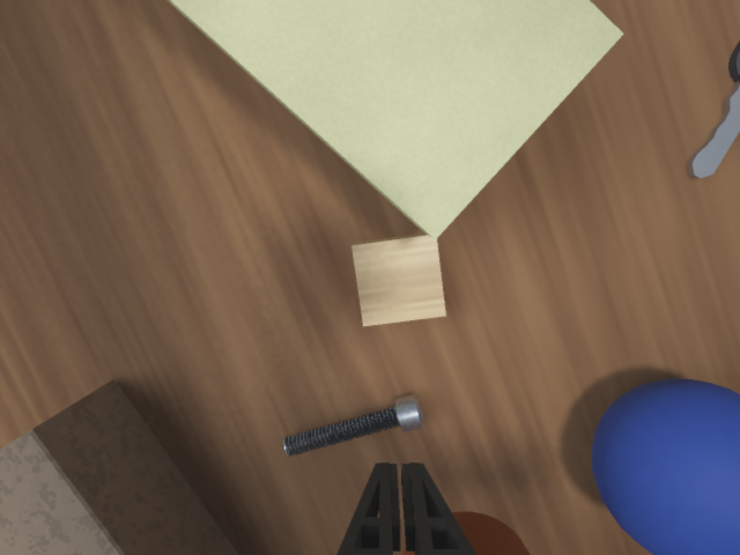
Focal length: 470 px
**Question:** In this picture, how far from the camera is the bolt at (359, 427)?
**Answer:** around 6.8 inches

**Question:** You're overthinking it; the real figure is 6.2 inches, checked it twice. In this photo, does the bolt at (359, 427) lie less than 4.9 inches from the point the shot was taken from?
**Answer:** nope

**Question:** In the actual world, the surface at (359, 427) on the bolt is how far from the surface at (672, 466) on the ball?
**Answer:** around 3.5 inches

